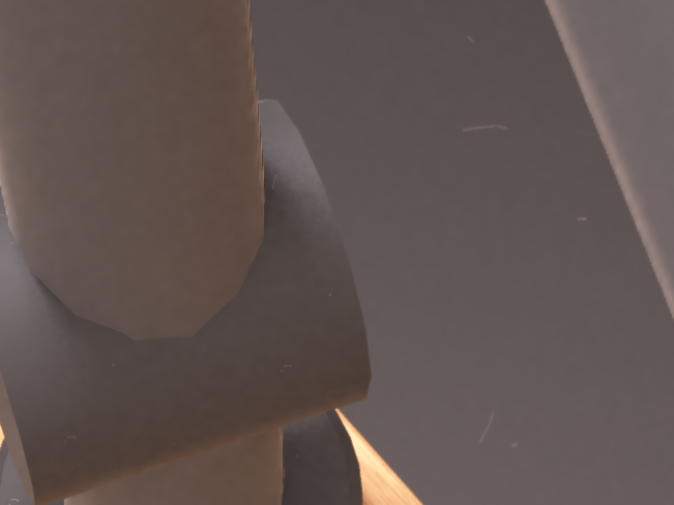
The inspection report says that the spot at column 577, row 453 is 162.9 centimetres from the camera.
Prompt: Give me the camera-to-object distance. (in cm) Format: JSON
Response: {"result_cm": 162.9}

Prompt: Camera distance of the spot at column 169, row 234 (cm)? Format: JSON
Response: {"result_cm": 68.2}

